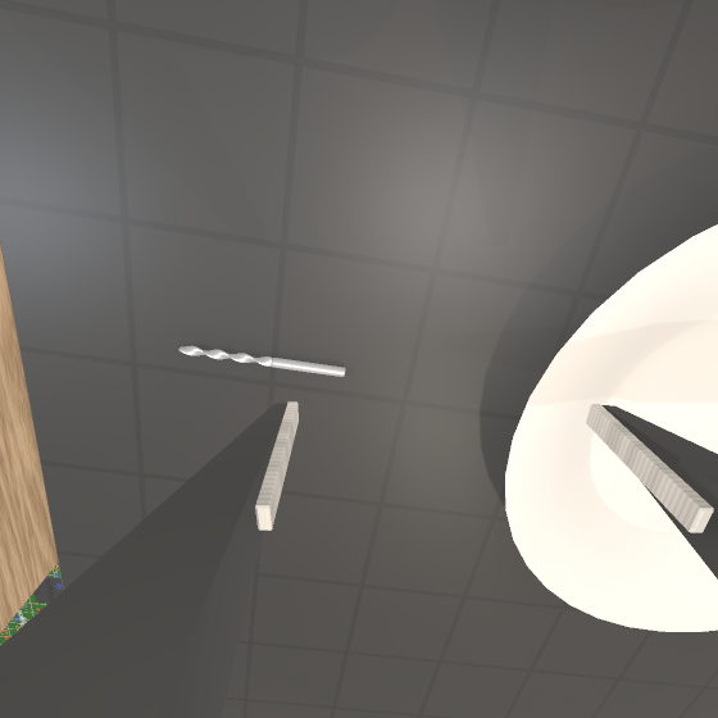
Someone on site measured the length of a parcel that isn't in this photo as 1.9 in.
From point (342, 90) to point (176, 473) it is 6 in.
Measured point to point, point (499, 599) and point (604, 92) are 8.3 in apart.
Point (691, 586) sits 6.8 in from the camera.
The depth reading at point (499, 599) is 7.7 in.
